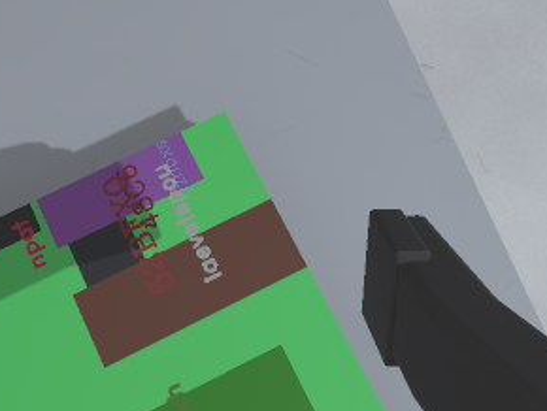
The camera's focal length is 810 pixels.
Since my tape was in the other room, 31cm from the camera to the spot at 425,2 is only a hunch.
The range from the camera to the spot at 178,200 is 20cm.
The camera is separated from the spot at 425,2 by 23cm.
